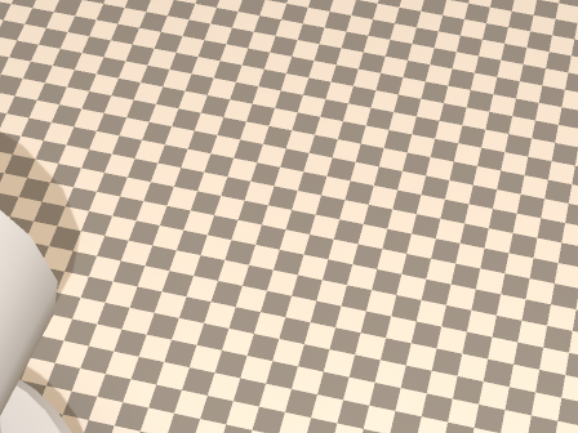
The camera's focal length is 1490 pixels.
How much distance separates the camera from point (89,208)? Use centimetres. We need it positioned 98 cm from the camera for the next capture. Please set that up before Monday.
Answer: 66 cm
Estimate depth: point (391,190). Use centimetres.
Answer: 66.3 cm
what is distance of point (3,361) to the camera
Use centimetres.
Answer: 45.4 cm
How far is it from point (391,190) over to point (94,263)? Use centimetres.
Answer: 13.5 cm
